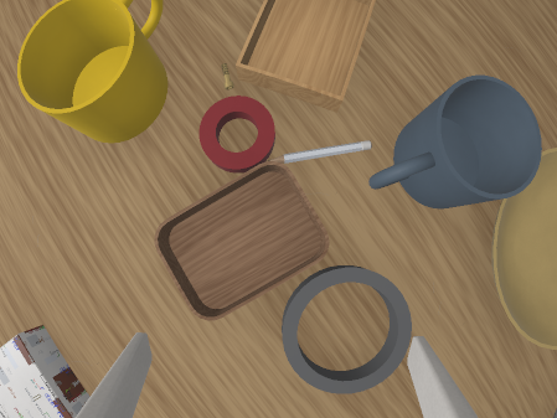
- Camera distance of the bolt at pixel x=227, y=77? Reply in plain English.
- It's roughly 30.9 centimetres from the lens.
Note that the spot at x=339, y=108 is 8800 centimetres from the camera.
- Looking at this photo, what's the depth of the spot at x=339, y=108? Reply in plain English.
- About 31.5 centimetres, going by the photo. Is 8800 centimetres a typo?
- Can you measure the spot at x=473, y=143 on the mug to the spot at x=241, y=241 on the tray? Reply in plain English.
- Looks like 21.1 centimetres.
